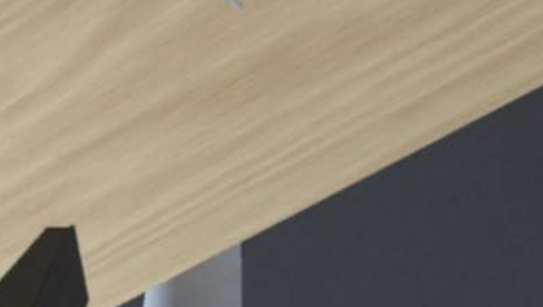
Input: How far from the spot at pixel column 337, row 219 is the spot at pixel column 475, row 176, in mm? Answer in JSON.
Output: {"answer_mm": 317}
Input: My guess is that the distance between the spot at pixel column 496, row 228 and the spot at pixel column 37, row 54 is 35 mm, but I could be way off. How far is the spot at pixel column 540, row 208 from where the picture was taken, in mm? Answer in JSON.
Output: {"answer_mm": 1684}
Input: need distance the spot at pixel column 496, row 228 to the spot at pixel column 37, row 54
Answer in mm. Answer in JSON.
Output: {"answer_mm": 1448}
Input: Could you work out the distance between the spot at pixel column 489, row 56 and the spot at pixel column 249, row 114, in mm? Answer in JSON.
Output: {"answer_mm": 155}
